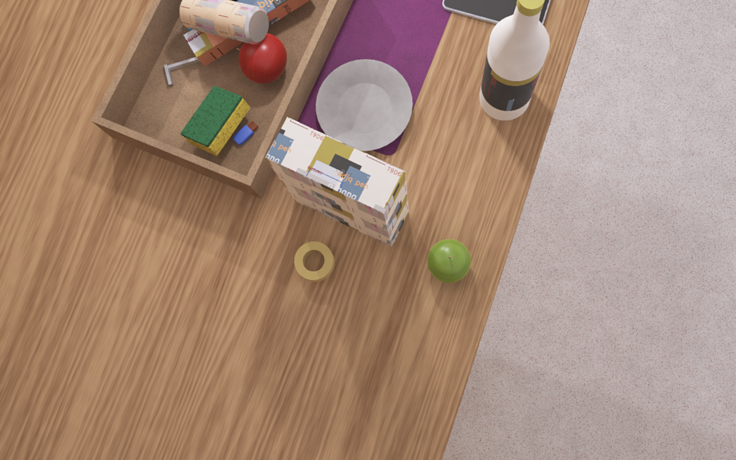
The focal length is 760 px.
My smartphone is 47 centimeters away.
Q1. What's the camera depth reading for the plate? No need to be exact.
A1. Roughly 117 centimeters

